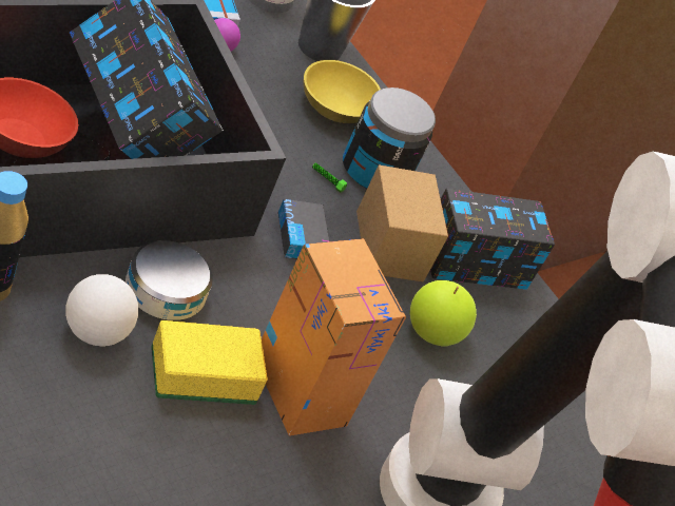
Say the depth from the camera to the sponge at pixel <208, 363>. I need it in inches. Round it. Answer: 55
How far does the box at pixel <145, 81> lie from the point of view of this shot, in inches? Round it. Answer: 59
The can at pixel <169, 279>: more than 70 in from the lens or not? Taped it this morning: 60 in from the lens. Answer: no
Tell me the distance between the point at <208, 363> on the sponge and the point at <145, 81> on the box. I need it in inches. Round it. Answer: 12
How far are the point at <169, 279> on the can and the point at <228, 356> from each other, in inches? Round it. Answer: 4
